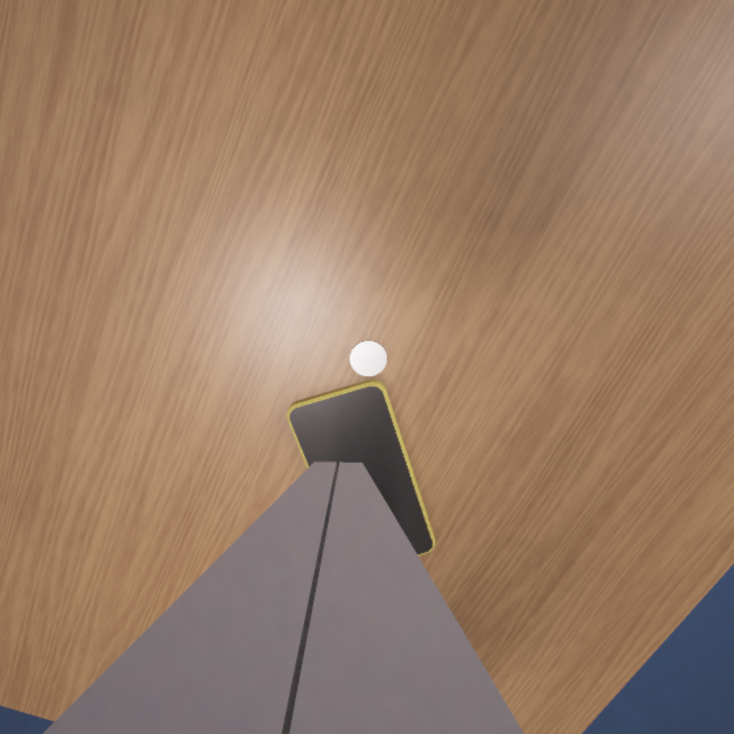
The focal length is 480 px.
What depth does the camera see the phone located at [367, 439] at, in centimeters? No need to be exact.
32 cm
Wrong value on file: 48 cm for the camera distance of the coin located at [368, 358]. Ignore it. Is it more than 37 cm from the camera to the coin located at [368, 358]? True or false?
False
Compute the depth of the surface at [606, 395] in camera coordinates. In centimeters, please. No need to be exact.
31 cm
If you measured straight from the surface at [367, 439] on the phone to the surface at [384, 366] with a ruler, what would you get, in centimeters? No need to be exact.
5 cm
